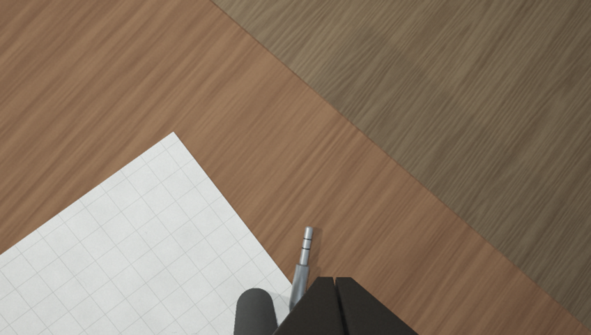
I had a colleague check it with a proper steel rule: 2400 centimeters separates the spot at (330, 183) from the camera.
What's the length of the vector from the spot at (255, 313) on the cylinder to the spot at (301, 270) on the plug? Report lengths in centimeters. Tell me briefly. About 5.8 centimeters.
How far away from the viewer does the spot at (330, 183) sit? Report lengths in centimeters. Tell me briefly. It looks closer to 28.9 centimeters, so I'd double-check that 2400 centimeters.
